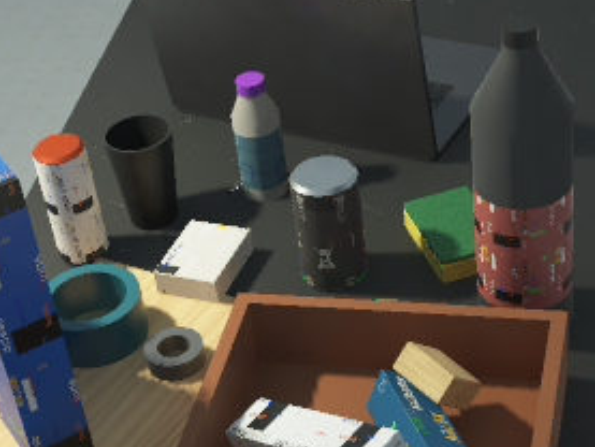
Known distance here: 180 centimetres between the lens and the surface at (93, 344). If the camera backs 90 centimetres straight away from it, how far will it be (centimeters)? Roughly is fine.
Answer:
270 centimetres
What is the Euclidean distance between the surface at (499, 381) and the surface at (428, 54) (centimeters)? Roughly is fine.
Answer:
73 centimetres
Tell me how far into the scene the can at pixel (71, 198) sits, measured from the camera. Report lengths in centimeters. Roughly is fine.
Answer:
193 centimetres
